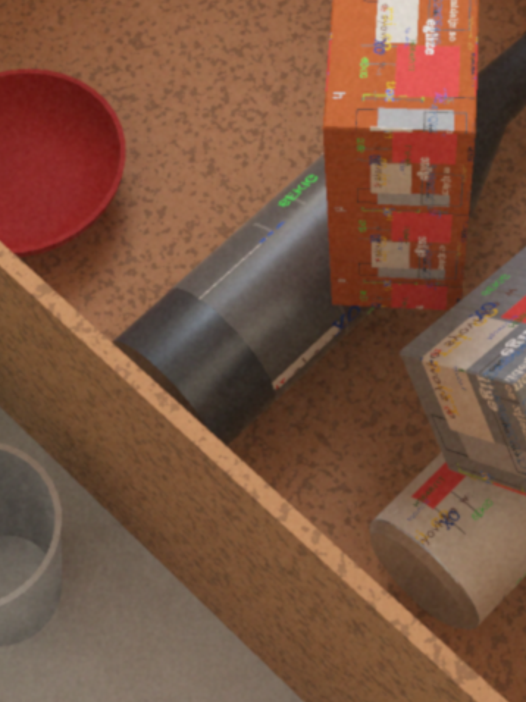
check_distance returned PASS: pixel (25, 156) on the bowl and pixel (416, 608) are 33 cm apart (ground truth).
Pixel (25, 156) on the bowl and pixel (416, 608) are 33 cm apart.
